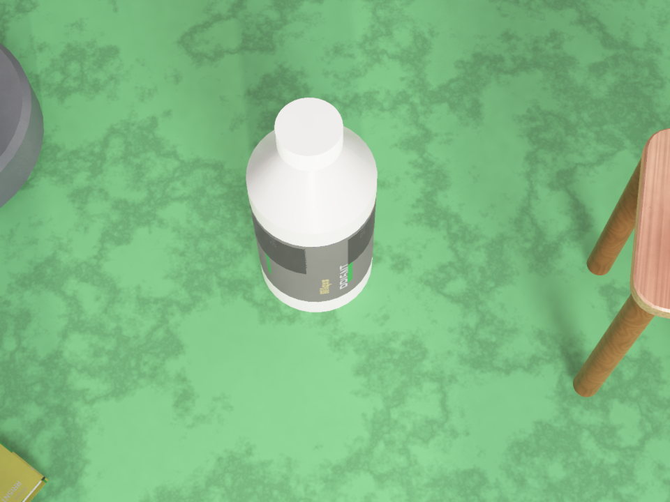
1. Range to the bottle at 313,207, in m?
0.467 metres
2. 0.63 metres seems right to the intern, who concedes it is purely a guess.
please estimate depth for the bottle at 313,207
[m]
0.467 metres
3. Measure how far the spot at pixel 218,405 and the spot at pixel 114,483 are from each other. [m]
0.066 metres
